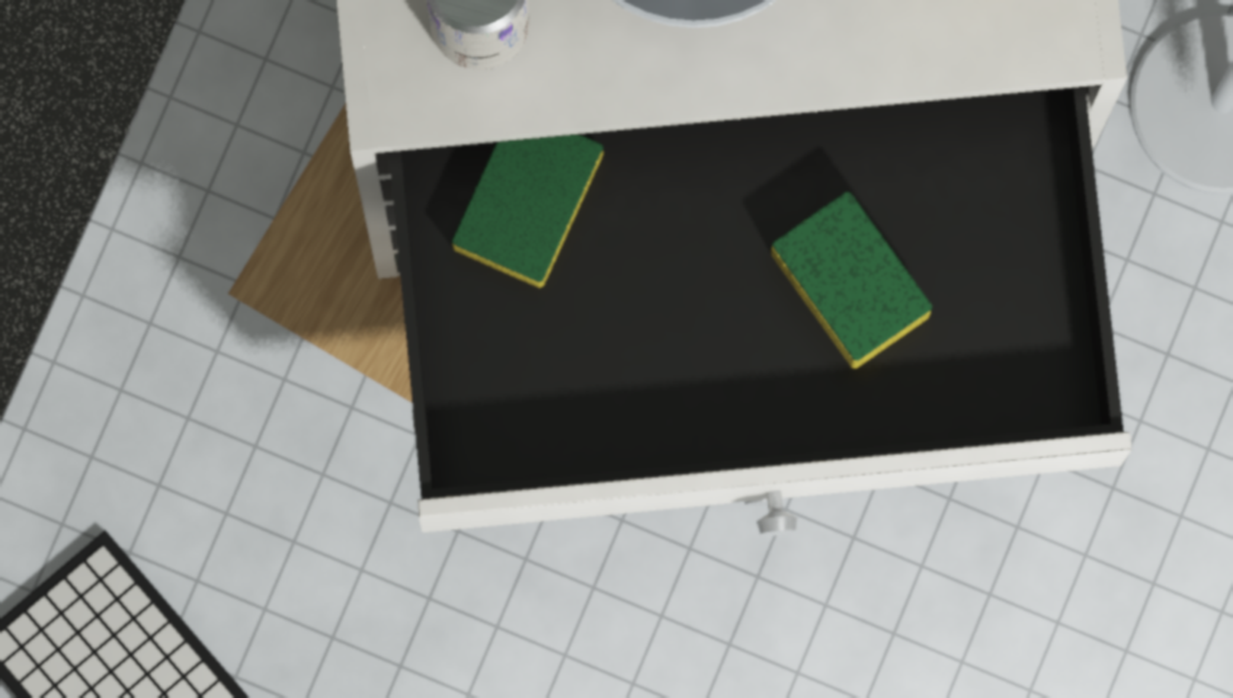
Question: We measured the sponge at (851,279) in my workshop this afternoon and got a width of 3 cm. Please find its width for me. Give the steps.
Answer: Real size = 3.0 cm (your figure)
No estimate is needed, so the answer is 3.0 cm.
